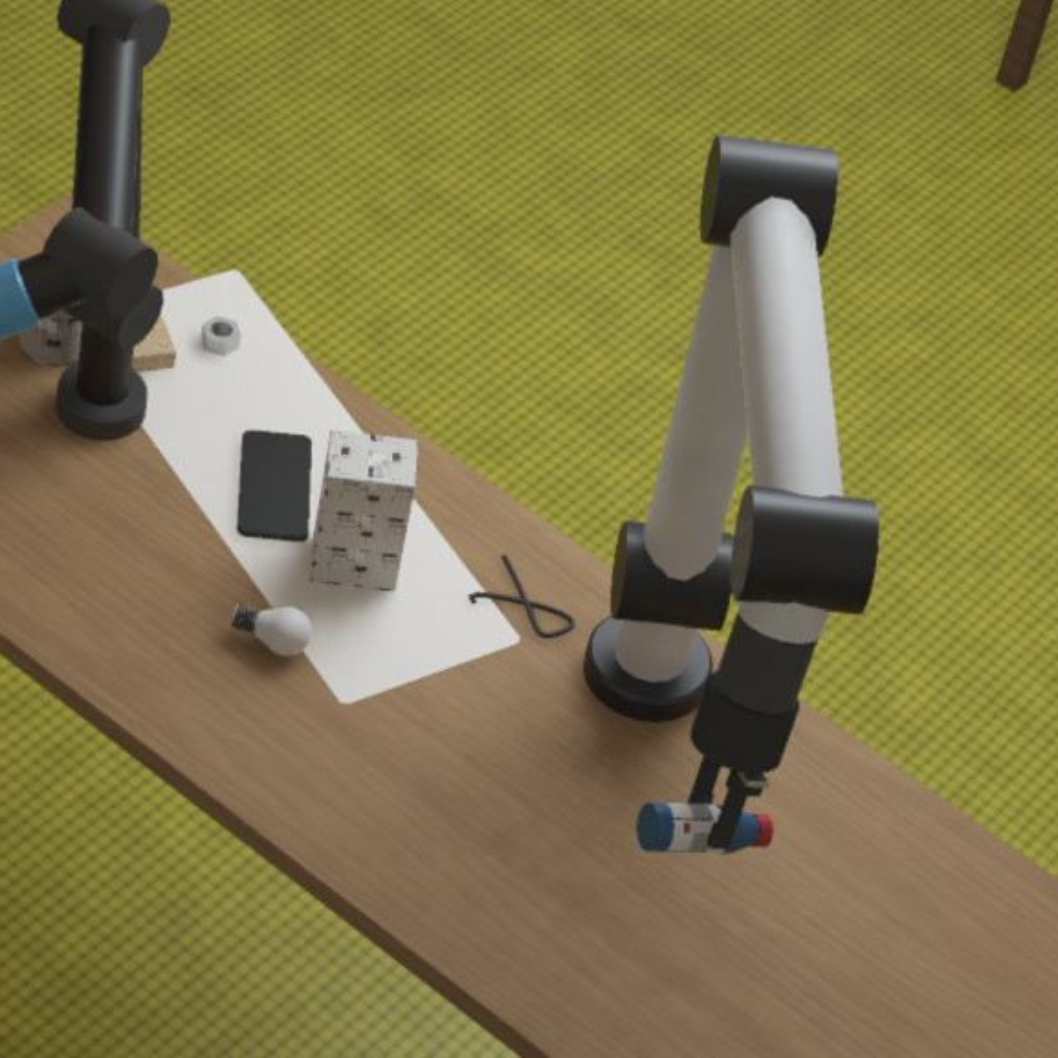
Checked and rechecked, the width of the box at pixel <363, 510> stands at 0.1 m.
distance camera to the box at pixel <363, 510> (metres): 4.09
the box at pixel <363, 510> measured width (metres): 0.1
